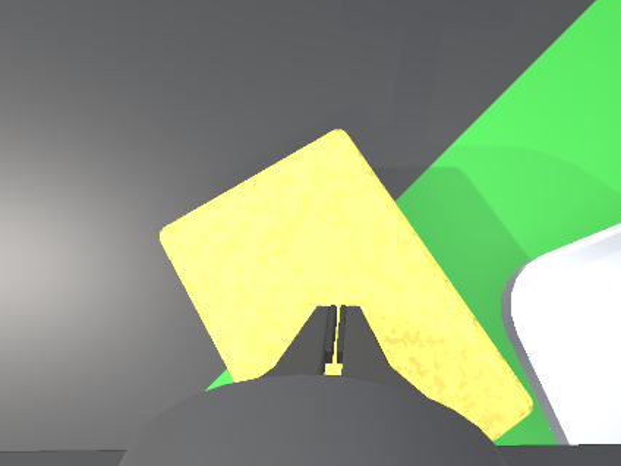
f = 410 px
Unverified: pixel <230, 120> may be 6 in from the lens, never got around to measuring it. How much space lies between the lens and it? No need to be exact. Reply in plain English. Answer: 7 in or so.
